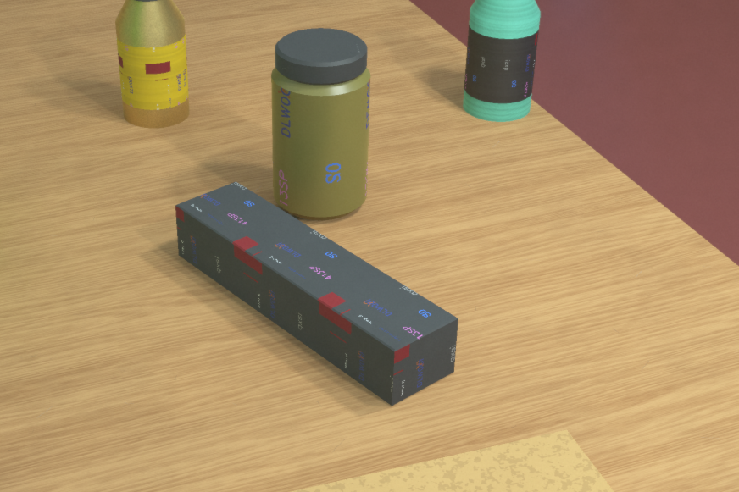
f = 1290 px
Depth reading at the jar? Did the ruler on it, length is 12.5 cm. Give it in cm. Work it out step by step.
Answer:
Real span ~ 12.5 cm (your figure)
Endpoints: (320, 28), (320, 219)
Span in pixels = 219 - 28 = 191 px
Distance from the camera = focal length * real span / span in pixels = 1290 * 12.5 / 191 = 84.4 cm
